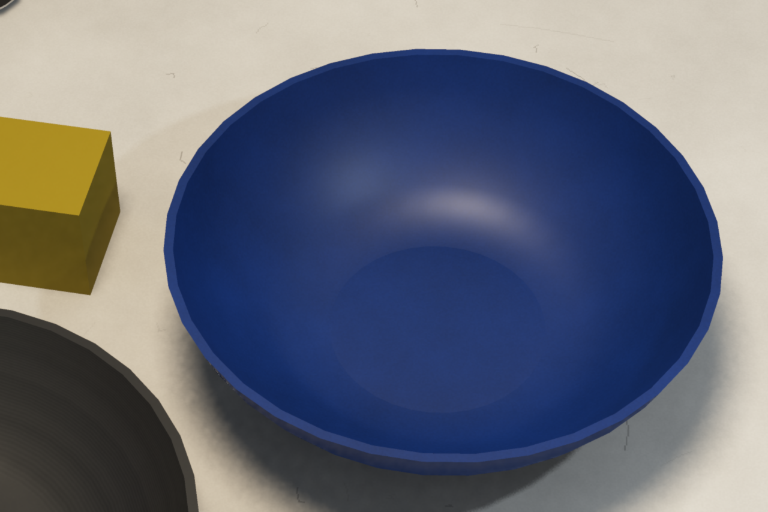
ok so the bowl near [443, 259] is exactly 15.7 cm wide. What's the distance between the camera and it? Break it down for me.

True size = 15.7 cm (from the question)
Opposite edges: (165, 262), (722, 262)
Apparent size = 722 - 165 = 557 px
Focal length ≈ 1920 px
Distance from the camera = focal length × true size / apparent size = 1920 × 15.7 / 557 = 54.1 cm
